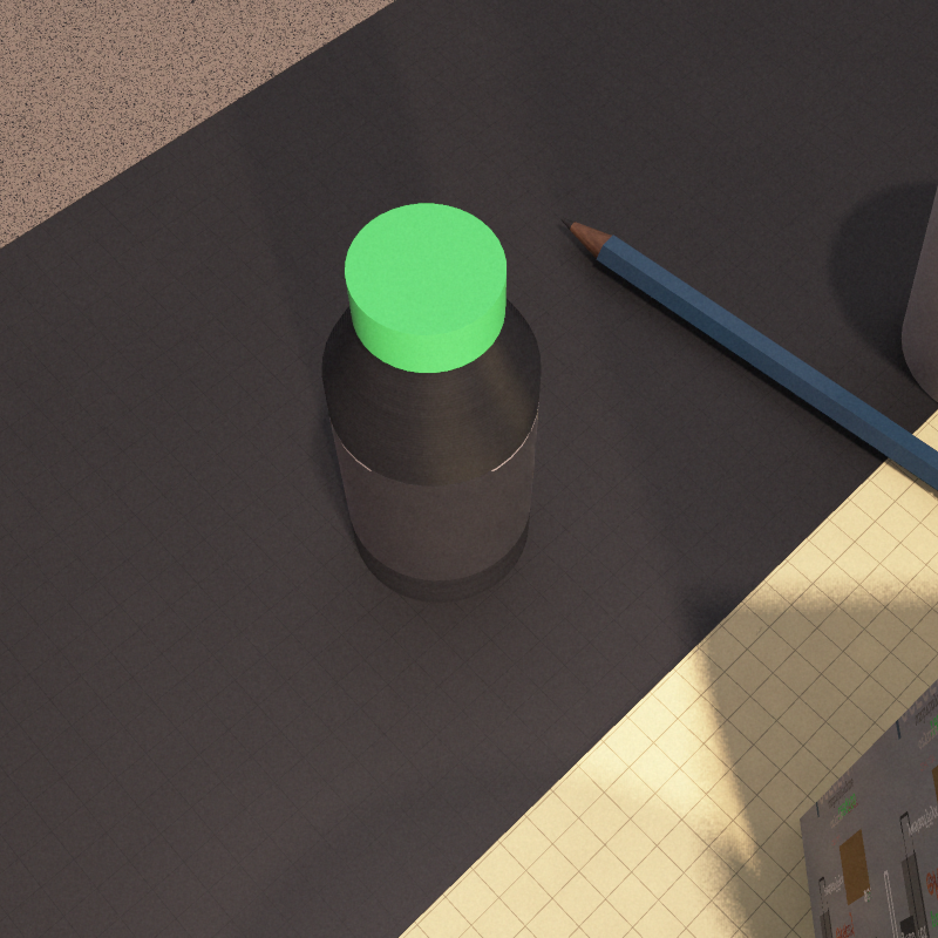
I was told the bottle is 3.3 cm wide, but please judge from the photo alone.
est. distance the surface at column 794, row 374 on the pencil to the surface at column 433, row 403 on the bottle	13.7 cm
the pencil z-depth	35.5 cm
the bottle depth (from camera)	25.3 cm
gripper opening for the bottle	4.3 cm
